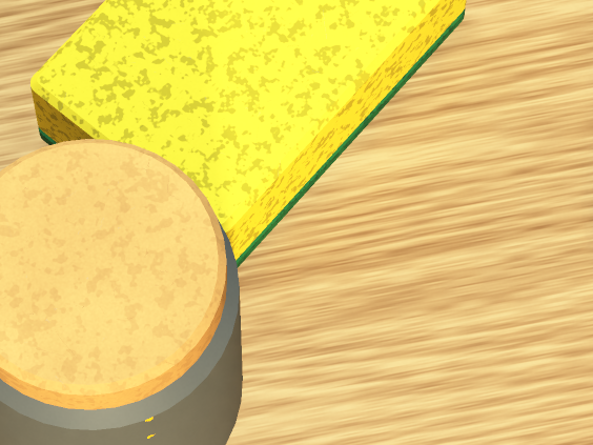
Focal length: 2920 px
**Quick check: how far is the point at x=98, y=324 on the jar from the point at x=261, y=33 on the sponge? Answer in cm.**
13cm

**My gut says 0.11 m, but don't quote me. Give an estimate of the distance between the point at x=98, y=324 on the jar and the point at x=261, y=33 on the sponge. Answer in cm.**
13cm

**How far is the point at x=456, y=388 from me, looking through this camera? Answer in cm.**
80.9cm

